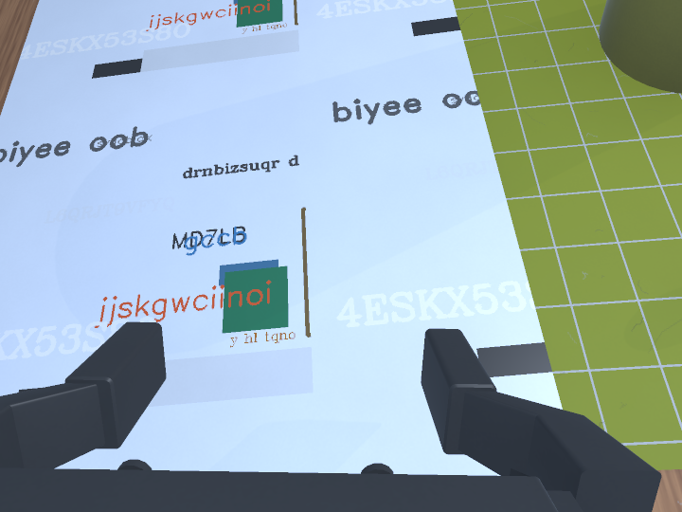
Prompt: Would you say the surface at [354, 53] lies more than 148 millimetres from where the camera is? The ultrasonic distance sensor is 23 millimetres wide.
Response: yes

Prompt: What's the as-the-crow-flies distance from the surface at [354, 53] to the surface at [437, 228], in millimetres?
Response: 93 millimetres

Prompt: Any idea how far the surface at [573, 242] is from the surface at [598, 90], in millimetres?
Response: 70 millimetres

